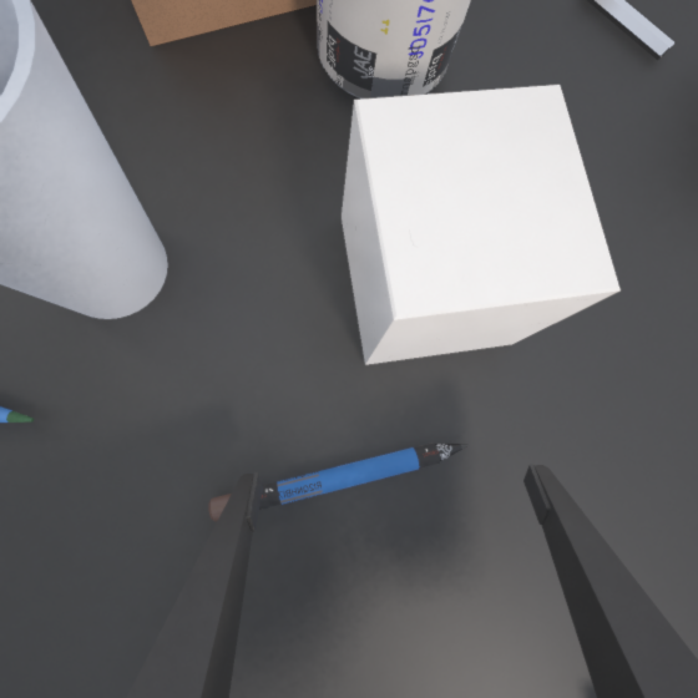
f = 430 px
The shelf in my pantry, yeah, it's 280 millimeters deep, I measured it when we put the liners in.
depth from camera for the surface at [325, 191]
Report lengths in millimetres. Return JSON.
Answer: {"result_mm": 197}
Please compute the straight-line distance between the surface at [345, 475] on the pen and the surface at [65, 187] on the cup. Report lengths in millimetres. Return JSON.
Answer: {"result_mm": 125}
